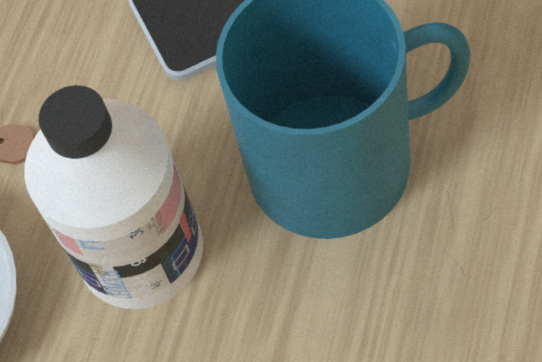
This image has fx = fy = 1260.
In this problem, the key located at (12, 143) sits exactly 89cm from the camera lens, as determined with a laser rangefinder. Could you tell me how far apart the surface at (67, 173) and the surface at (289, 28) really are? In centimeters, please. 18.3
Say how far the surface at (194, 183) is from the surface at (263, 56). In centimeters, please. 10.9
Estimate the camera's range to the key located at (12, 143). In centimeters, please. 89
